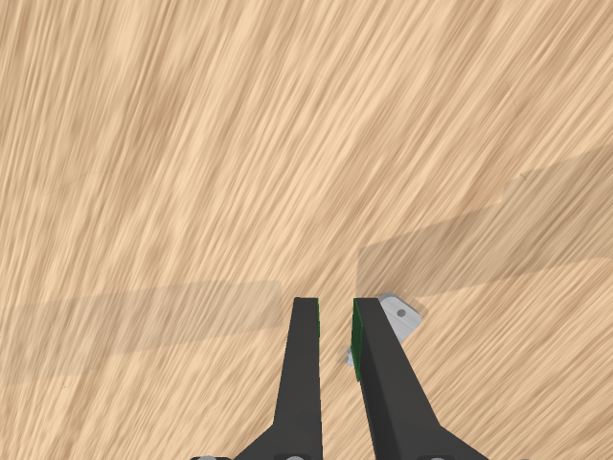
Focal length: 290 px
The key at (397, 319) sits 5 inches from the camera.
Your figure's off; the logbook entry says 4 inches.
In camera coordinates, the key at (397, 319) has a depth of 4 inches.
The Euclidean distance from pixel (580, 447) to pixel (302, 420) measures 6 inches.
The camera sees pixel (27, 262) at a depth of 4 inches.
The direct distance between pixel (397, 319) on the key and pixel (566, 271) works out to 2 inches.
